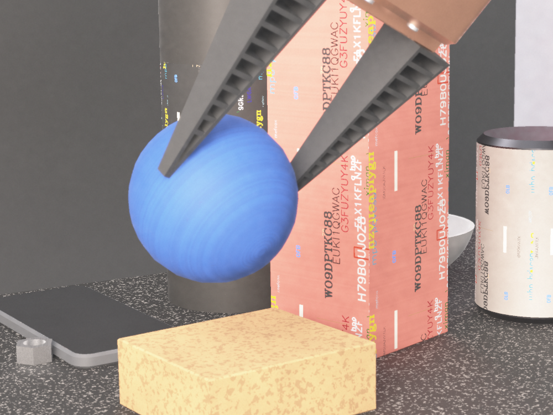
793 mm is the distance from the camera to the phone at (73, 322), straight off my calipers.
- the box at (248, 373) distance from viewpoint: 609 mm.
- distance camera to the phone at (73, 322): 793 mm.
